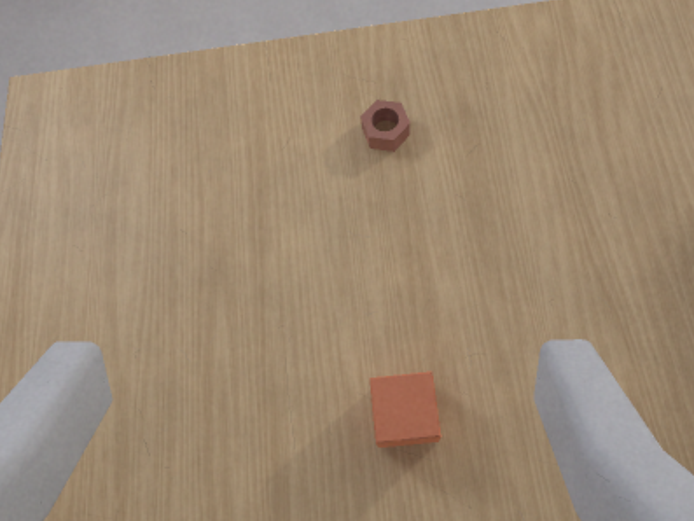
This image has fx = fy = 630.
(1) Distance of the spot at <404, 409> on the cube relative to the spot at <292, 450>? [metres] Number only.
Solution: 0.083
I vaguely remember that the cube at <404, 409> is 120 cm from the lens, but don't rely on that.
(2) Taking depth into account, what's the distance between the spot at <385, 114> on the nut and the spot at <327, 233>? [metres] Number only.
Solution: 0.102
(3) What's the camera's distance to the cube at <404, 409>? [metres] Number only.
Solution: 0.365
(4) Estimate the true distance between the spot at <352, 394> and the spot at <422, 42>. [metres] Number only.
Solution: 0.282
